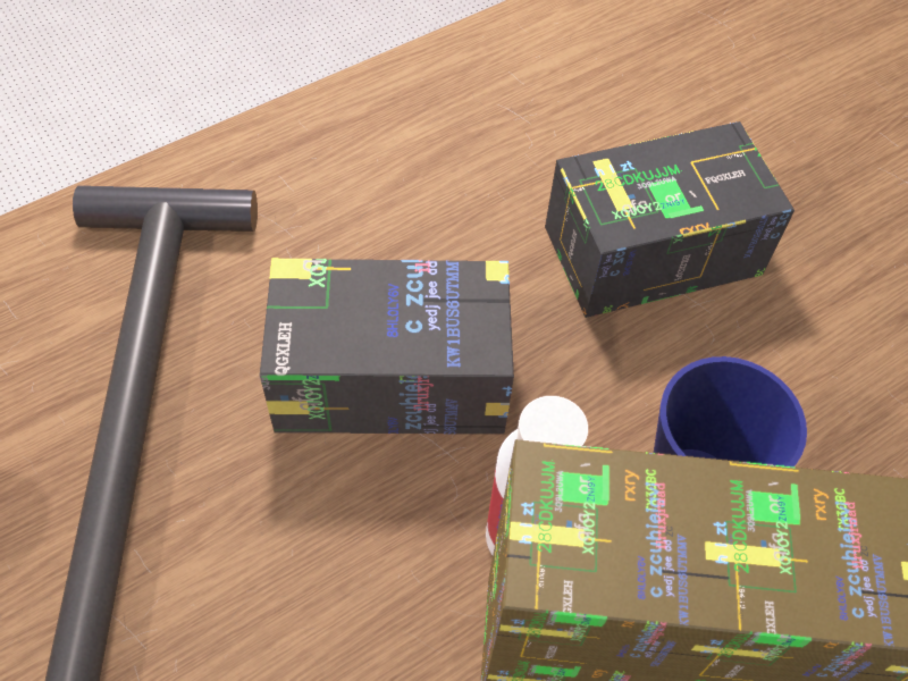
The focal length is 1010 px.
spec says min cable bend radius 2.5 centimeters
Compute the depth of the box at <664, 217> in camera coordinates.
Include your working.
Actual span ≈ 14.0 cm
Edges: (552, 243), (779, 188)
Span in the image = sqrt((779 - 552)^2 + (243 - 188)^2) = 234 px
Depth = focal length * actual span / span in the image = 1010 * 14.0 / 234 = 60.4 cm
